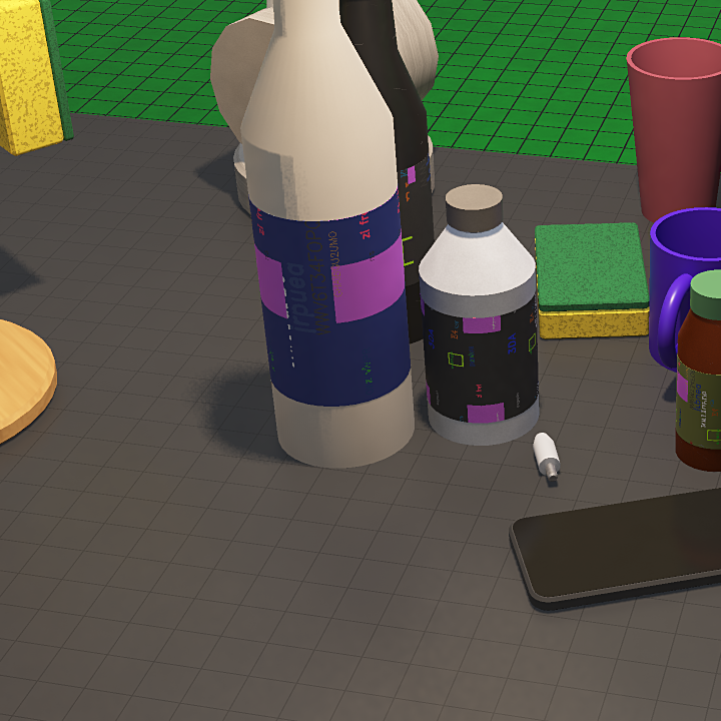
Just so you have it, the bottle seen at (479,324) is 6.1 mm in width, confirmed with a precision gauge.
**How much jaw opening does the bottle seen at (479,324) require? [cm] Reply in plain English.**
About 6.1 cm, going by the photo. Is 6.1 mm a typo?

